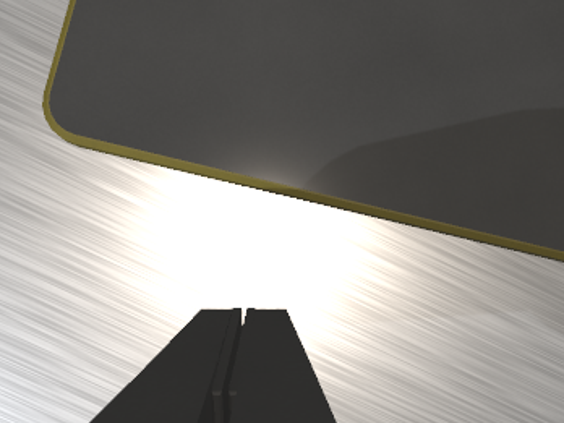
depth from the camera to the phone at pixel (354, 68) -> 0.169 m
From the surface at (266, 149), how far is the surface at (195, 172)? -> 0.018 m
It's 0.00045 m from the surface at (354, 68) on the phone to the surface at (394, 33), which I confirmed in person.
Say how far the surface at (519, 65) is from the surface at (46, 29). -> 0.122 m
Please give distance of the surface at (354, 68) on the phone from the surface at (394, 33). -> Roughly 0.014 m. The 0.00045 m figure must have the wrong number or unit.
